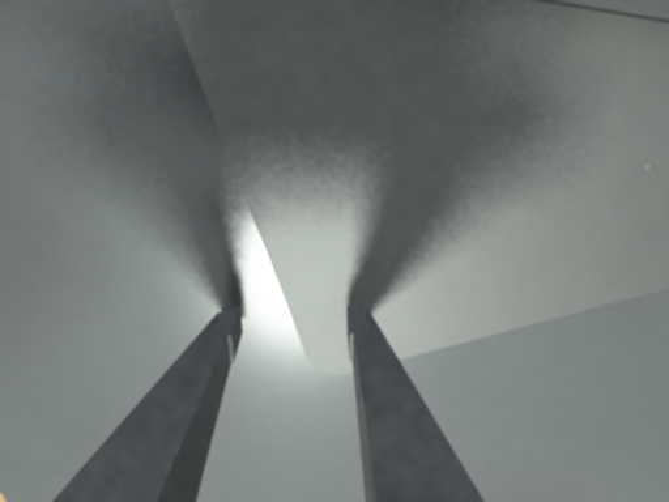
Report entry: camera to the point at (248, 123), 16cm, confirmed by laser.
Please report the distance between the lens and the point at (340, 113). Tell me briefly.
It's 15.9cm away.
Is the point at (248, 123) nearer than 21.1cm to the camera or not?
yep
